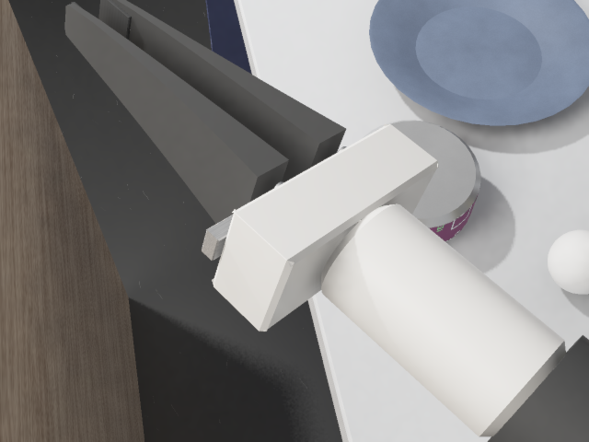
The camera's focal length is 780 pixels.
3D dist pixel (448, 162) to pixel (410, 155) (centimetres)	22.6
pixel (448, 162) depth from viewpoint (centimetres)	50.2
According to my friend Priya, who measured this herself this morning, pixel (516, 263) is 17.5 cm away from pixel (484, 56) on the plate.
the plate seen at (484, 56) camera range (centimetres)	58.6
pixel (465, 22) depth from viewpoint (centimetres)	60.5
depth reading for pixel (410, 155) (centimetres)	28.1
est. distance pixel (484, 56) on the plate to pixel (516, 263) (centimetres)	17.5
